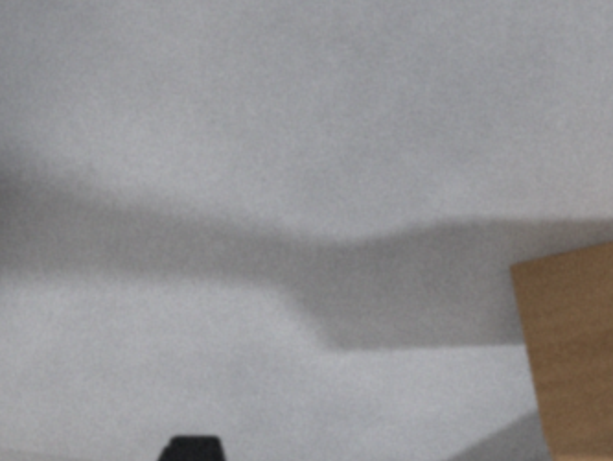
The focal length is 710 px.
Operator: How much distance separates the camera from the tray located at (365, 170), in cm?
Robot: 10.9 cm
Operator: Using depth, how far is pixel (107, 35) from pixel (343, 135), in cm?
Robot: 3.3 cm
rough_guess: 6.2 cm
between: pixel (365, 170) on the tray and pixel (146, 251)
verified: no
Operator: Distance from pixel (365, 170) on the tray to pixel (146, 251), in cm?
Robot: 4.1 cm
